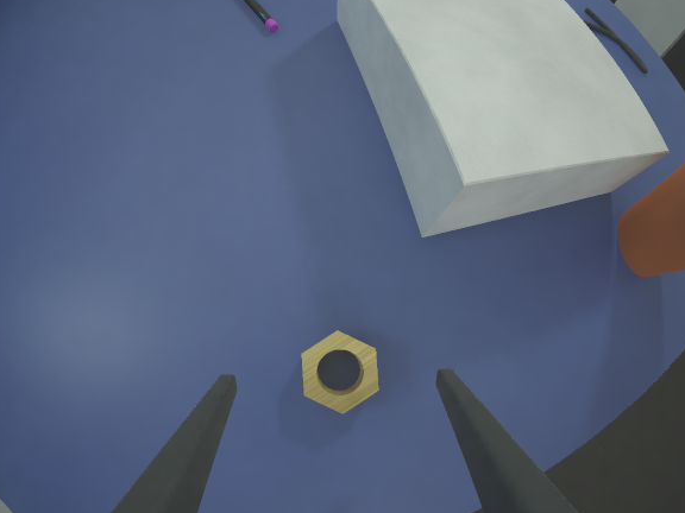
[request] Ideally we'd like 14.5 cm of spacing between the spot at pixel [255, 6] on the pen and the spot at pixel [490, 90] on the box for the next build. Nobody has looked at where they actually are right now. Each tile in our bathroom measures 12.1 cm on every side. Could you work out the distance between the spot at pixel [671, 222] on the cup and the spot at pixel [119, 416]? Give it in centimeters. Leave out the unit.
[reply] 32.3
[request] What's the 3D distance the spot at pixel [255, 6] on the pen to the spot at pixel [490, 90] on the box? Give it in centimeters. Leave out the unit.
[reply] 20
